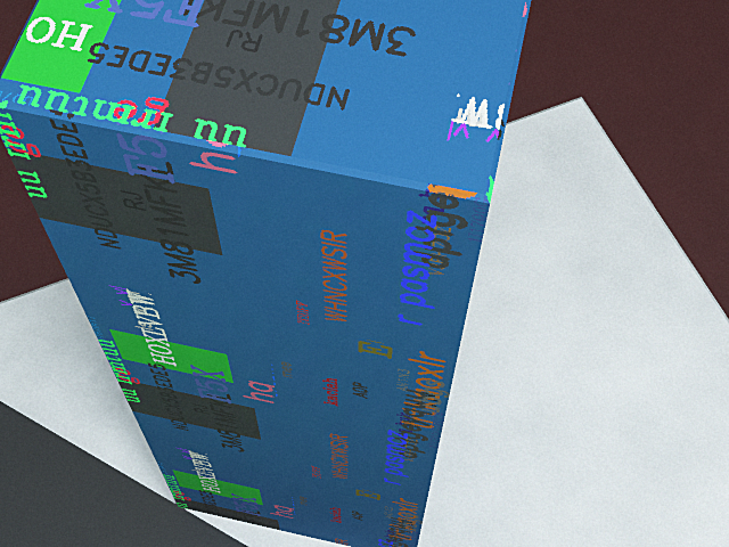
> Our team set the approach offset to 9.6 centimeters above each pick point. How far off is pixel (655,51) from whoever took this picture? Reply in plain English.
143 centimeters from the camera.
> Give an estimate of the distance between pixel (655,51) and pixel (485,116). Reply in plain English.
Roughly 135.7 centimeters in a straight line.
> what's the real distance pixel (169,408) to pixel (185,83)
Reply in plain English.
The distance is about 11.3 centimeters.
